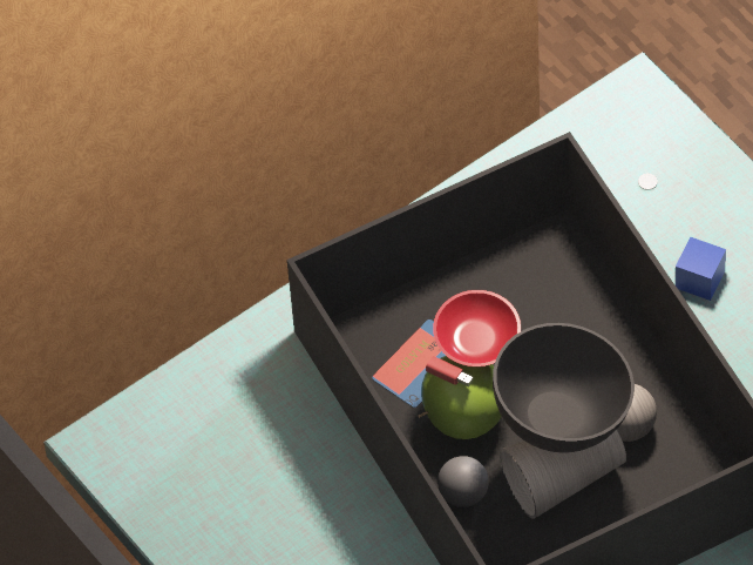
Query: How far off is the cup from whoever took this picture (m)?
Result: 4.09 metres
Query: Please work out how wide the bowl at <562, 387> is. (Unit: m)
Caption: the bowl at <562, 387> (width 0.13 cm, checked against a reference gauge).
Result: Roughly 0.13 metres. The 0.13 cm figure must have the wrong number or unit.
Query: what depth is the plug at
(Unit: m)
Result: 4.1 metres
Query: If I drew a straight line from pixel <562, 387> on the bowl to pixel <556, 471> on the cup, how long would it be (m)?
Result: 0.09 metres
